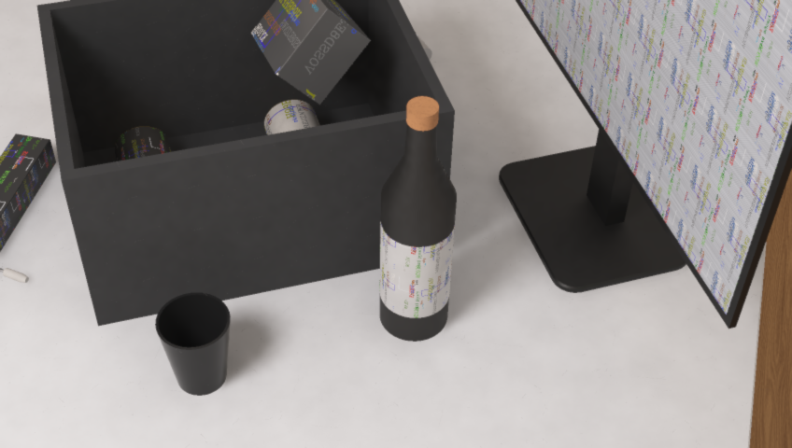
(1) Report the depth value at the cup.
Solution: 1241 mm
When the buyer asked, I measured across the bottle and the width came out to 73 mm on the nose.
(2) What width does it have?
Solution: 73 mm
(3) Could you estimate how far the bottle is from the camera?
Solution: 1172 mm
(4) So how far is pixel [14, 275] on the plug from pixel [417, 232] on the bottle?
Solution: 485 mm
